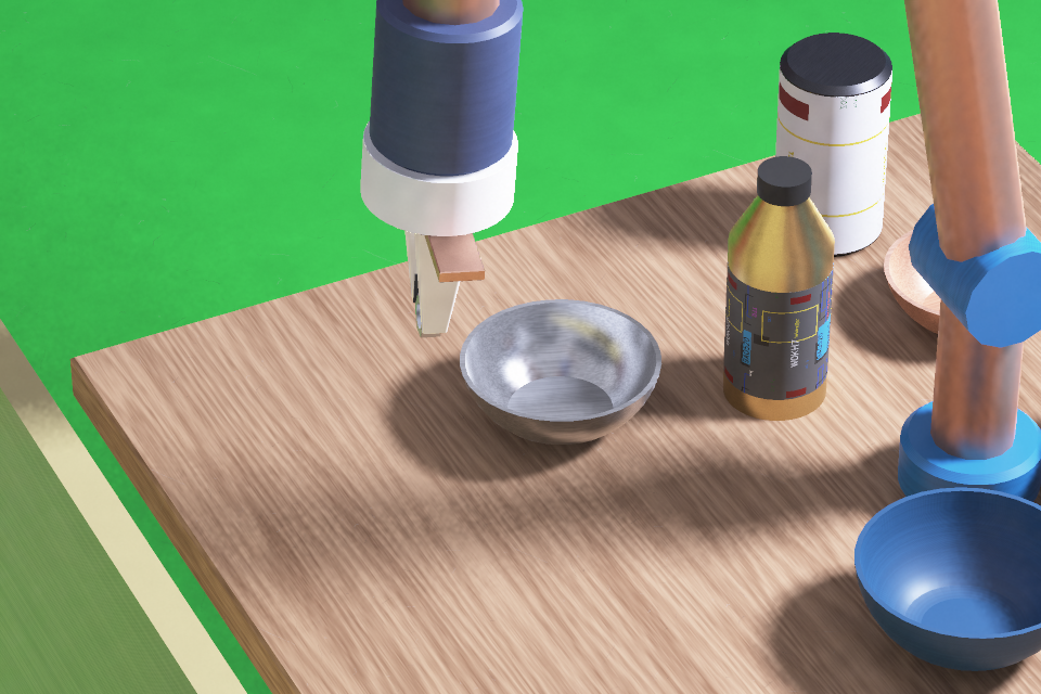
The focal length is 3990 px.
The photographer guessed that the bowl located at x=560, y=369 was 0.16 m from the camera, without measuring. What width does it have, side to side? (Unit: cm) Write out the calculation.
Depth: about 224.5 cm
Endpoints: (462, 371), (659, 371)
Size in the image = 659 - 462 = 197 px
Physical size = depth * size in the image / focal length = 224.5 * 197 / 3990 = 11.1 cm
